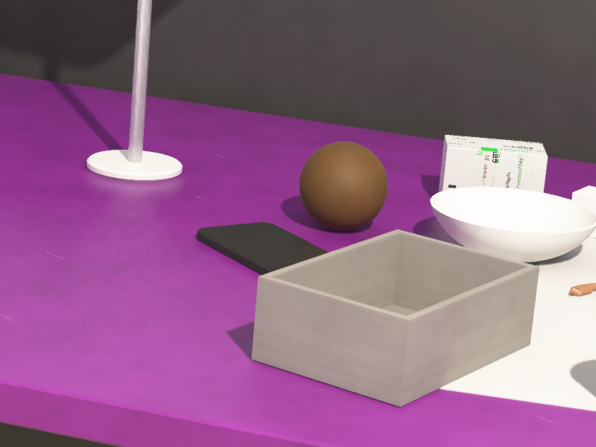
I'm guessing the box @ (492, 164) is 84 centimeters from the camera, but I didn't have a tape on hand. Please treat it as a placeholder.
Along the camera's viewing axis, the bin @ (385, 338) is 121.8 centimeters out.
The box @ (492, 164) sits 168.3 centimeters from the camera.
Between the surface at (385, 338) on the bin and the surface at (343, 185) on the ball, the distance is 35.9 centimeters.
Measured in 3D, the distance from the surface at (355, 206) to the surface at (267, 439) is 43.2 centimeters.
